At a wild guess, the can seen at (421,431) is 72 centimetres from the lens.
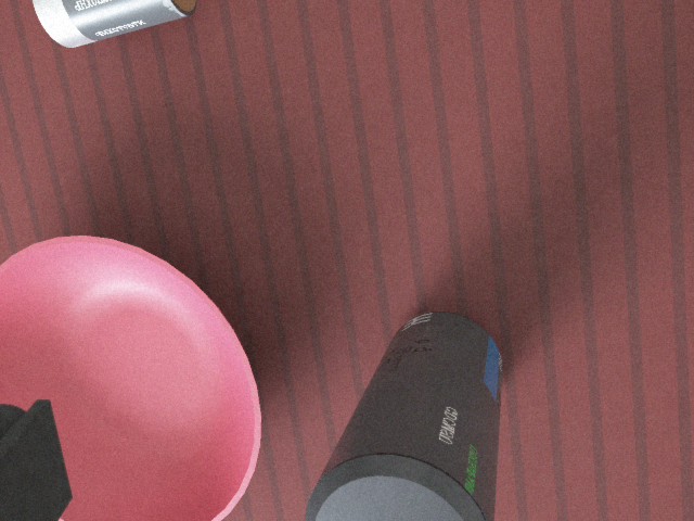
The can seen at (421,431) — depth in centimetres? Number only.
18.9
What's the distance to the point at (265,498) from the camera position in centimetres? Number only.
34.7
